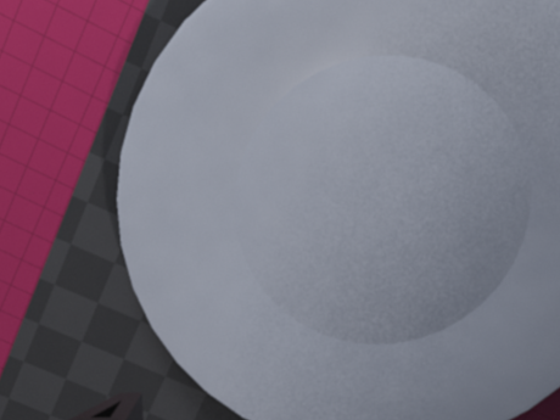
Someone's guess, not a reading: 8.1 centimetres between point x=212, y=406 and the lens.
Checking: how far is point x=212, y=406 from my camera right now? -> Approx. 31.9 centimetres.
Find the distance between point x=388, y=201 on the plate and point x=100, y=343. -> Approx. 16.5 centimetres.
